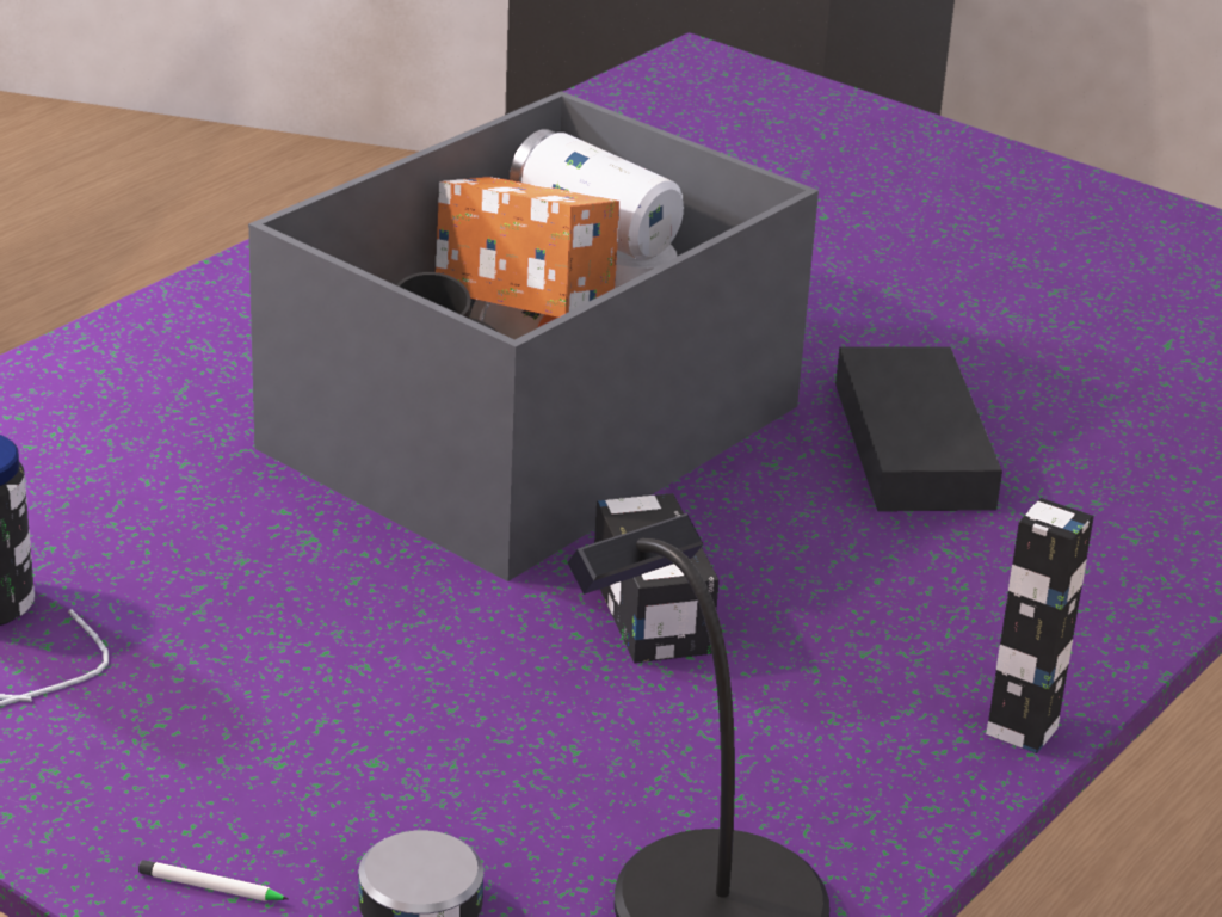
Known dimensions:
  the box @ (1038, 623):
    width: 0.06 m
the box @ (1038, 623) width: 0.06 m
